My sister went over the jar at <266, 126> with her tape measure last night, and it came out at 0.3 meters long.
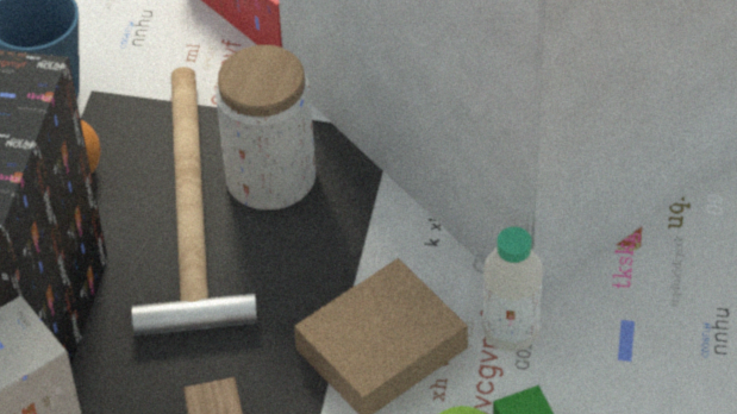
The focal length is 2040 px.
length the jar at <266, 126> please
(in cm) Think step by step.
Real size ≈ 30.0 cm (from the question)
There's nothing to calculate: the length is 30.0 cm.
